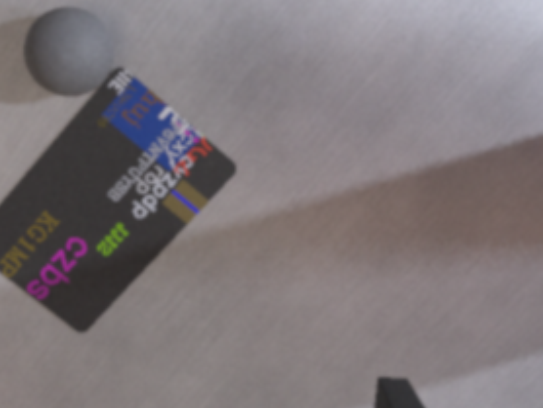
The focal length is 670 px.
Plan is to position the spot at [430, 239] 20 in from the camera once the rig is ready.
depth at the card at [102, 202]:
8.9 in.
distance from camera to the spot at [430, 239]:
9.7 in.
